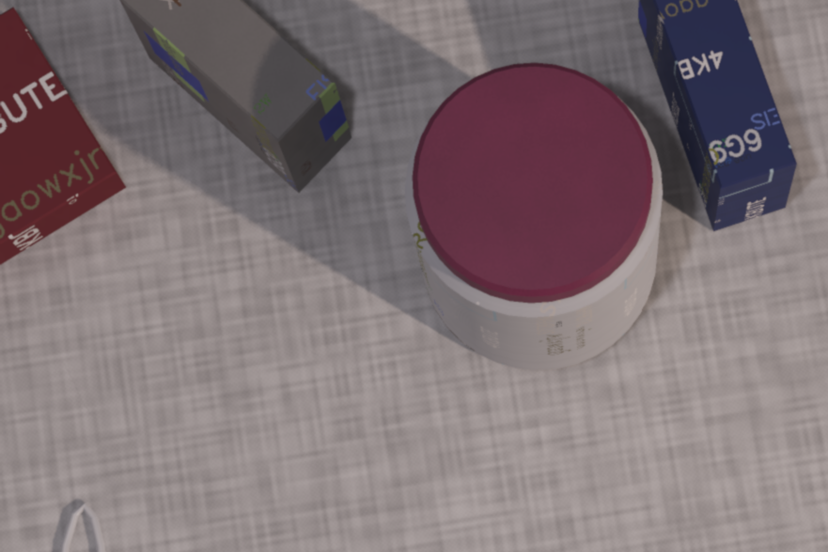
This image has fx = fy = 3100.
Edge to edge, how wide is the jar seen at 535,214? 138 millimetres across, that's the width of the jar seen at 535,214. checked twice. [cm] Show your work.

Physical size = 13.8 cm (as stated)
There's nothing to calculate: the width is 13.8 cm.
